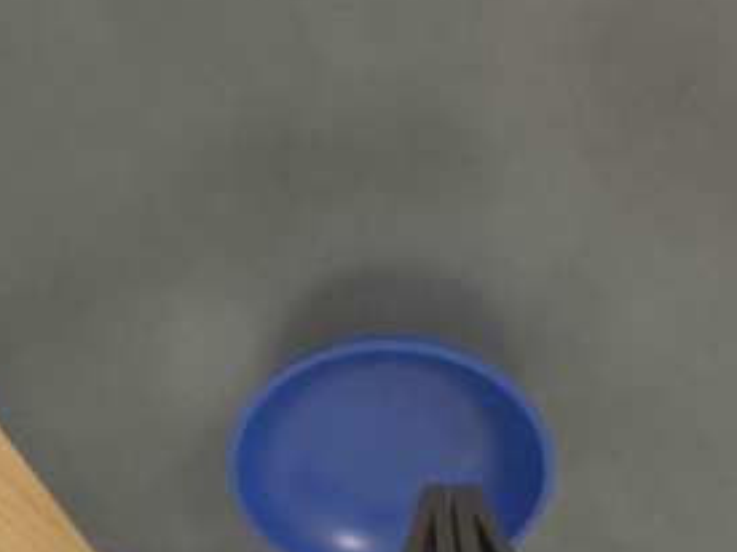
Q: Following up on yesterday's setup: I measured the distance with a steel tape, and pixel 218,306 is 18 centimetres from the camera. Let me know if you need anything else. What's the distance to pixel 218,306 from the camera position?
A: Seen from the camera, pixel 218,306 lies at a depth of 18 centimetres.
